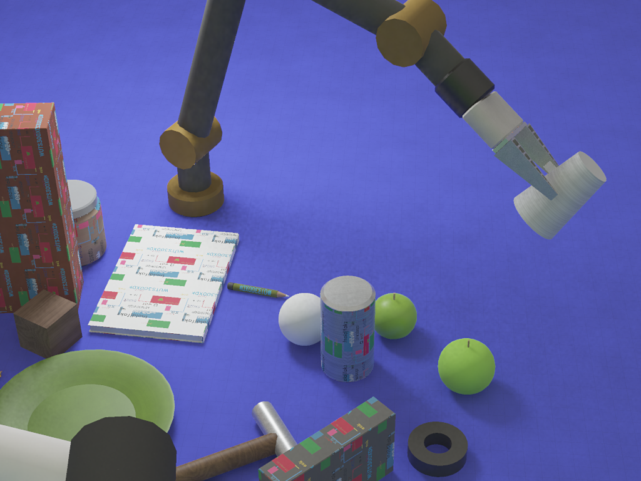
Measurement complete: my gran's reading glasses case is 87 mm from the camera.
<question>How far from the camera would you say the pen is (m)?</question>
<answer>1.59</answer>
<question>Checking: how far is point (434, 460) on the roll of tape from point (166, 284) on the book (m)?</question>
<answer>0.47</answer>
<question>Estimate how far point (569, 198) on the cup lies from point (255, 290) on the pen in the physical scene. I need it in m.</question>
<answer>0.44</answer>
